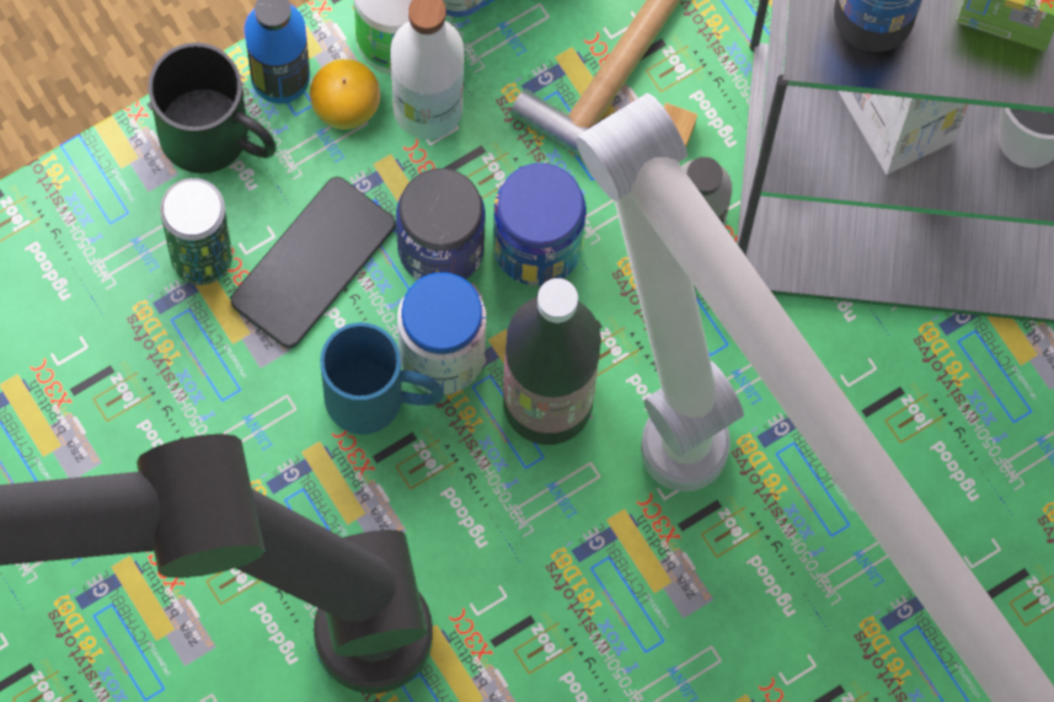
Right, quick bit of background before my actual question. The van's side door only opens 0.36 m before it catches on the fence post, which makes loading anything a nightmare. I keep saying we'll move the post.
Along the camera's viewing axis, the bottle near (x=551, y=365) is 3.1 m out.
